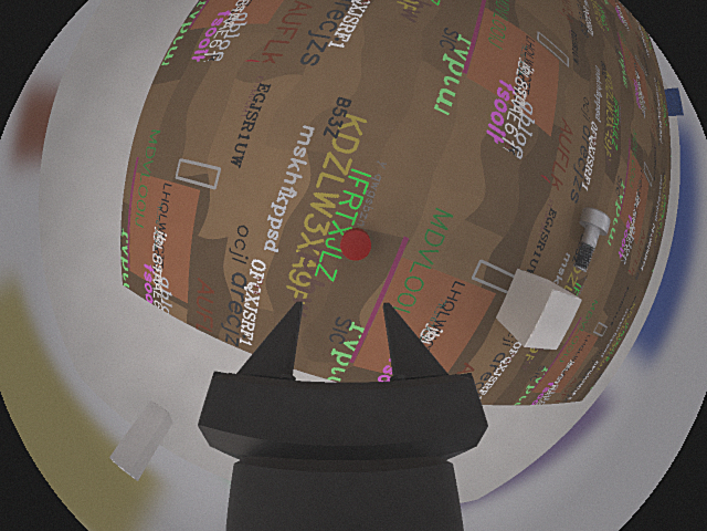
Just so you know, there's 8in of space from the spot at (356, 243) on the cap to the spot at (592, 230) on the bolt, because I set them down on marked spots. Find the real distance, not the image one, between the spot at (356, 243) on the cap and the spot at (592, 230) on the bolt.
8in.

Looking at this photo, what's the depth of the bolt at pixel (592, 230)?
5in.

